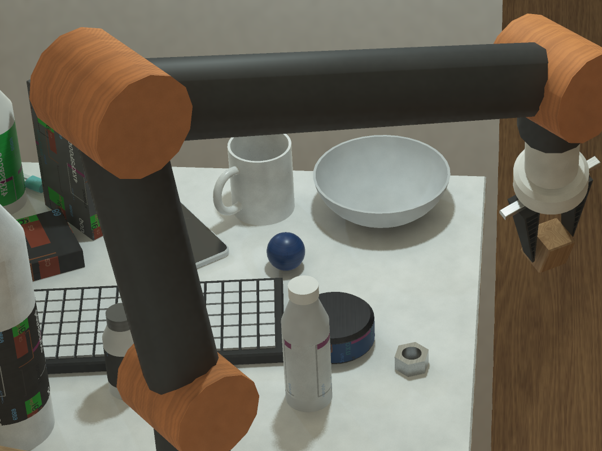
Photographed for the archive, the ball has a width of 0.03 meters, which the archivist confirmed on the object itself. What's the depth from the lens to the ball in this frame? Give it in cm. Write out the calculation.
Actual span ≈ 3.0 cm (given)
Edge pixels: (272, 265), (299, 237)
Span in the image = sqrt((299 - 272)^2 + (265 - 237)^2) = 39 px
Focal length ≈ 1850 px
Distance from the camera = focal length * actual span / span in the image = 1850 * 3.0 / 39 = 142.3 cm
